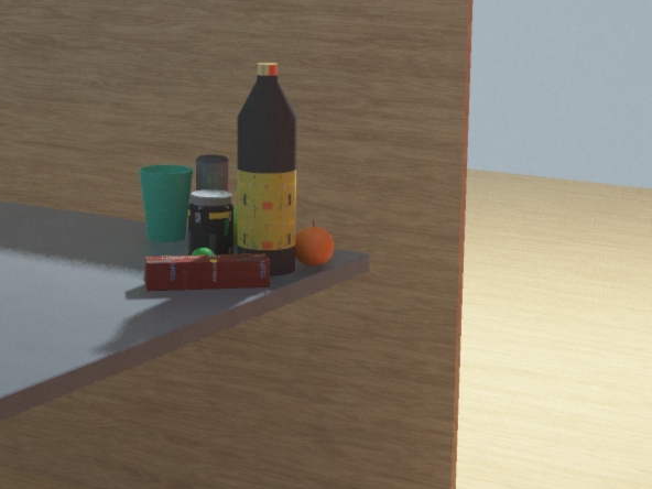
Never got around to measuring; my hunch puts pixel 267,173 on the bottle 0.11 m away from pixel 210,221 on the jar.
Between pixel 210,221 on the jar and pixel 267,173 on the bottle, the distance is 0.14 m.
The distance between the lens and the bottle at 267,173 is 2.34 m.
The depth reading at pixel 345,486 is 3.02 m.
